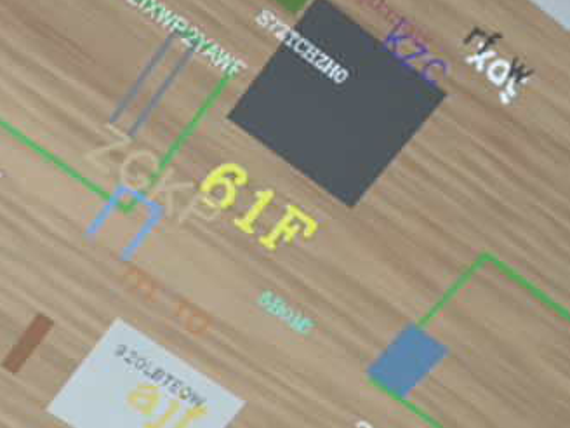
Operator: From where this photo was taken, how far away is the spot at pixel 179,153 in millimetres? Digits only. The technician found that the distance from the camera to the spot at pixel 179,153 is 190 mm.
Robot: 190
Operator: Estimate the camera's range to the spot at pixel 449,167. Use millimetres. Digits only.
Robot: 199
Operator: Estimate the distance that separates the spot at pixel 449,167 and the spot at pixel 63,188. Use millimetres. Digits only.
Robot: 91
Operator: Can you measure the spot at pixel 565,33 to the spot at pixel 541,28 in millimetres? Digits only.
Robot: 6
